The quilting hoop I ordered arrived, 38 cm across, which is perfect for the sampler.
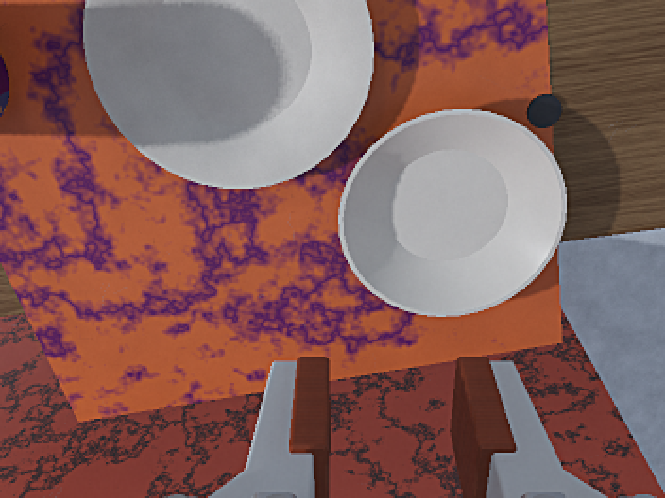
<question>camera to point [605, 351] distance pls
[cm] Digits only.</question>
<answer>141.7</answer>
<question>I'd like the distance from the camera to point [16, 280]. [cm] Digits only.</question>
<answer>47.1</answer>
